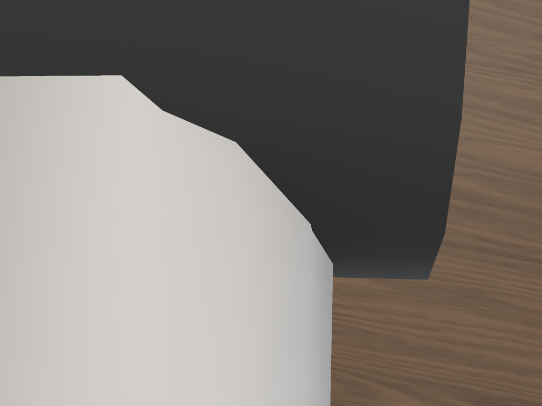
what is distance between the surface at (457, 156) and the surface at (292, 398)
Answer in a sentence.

Between the surface at (457, 156) and the surface at (292, 398), the distance is 1174 millimetres.

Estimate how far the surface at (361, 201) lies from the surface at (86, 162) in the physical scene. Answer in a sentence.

In the real scene, the surface at (86, 162) and the surface at (361, 201) are separated by 44 millimetres, point to point.

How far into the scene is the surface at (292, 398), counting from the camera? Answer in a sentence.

Measured from the camera, the surface at (292, 398) is 210 millimetres away.

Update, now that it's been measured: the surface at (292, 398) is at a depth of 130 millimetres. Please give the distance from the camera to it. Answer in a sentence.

The surface at (292, 398) has a depth from the camera of 130 millimetres.

